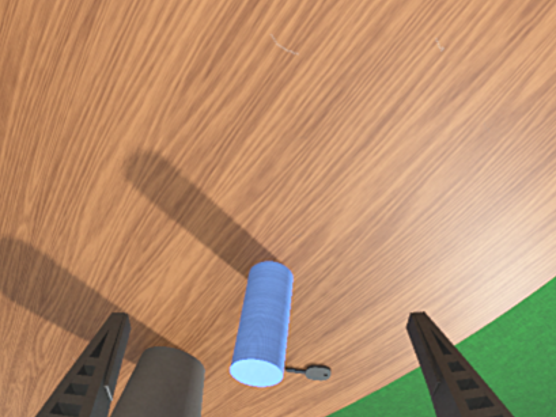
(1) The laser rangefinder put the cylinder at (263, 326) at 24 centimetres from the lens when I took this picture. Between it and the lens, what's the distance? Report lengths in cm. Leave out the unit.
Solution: 24
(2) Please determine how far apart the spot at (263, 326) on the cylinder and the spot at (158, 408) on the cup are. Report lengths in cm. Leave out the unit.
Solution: 13.5
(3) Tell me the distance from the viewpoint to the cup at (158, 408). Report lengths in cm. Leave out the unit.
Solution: 30.5
